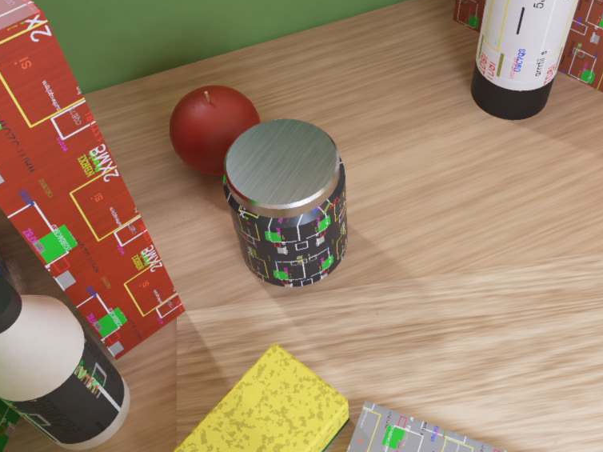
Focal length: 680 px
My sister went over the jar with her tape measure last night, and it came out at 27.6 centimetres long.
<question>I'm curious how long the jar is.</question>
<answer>27.6 centimetres.</answer>
